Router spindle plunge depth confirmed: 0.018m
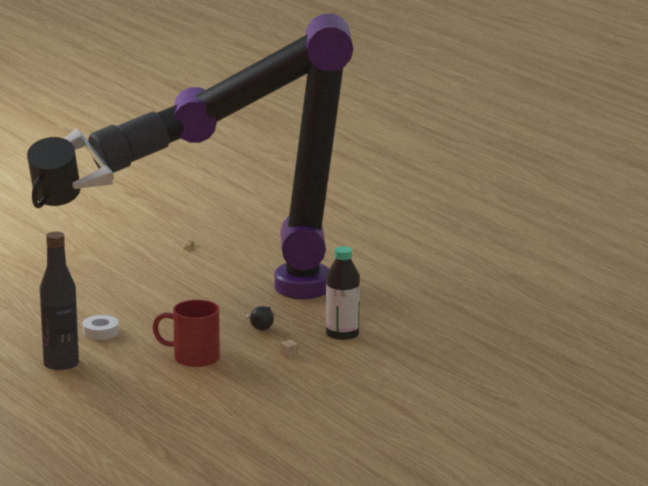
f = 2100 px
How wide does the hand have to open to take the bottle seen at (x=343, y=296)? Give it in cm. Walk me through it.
Distance ≈ 356.6 cm
Opposite edges: (326, 292), (359, 292)
Size in pixels = 359 − 326 = 33 px
Real size = distance × size in pixels ÷ focal length = 356.6 × 33 ÷ 2100 = 5.6 cm
